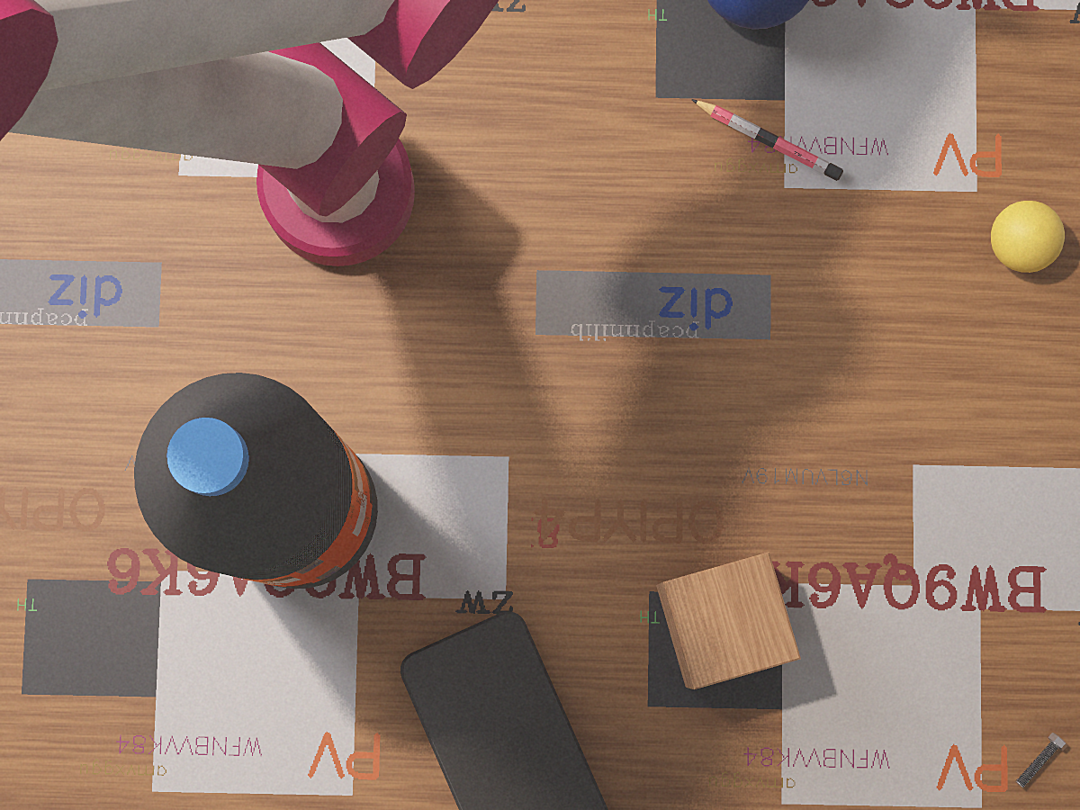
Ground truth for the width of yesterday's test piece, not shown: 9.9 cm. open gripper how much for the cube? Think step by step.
Depth ≈ 101.1 cm
Opposite edges: (671, 638), (784, 605)
Size in pixels = sqrt((784 - 671)^2 + (638 - 605)^2) = 118 px
Focal length ≈ 1930 px
Actual size = depth * size in pixels / focal length = 101.1 * 118 / 1930 = 6.2 cm
